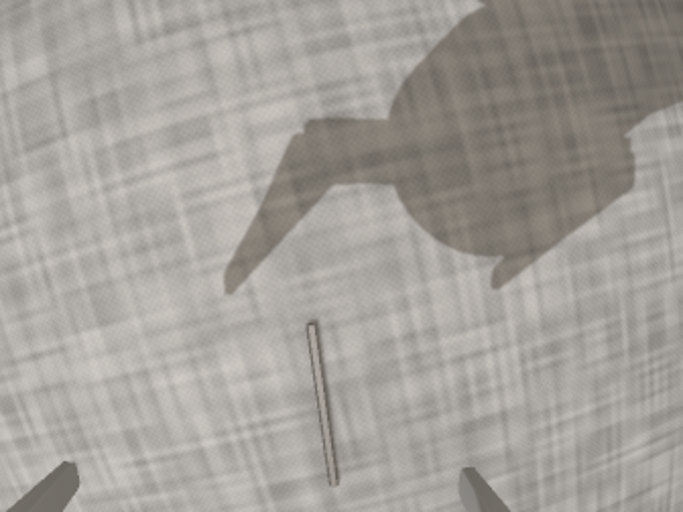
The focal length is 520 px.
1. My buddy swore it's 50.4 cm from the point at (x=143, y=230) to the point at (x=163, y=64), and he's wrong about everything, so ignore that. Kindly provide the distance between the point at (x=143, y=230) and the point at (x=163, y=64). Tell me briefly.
My estimate is 5.8 cm.
